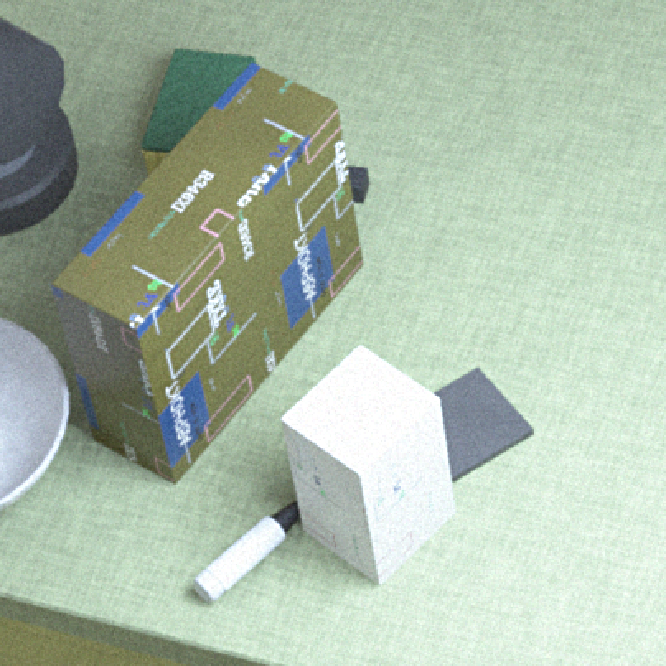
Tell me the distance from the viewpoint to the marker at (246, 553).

2.2 m

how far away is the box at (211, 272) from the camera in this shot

2.18 m

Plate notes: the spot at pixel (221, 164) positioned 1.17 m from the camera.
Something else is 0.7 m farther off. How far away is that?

1.87 m

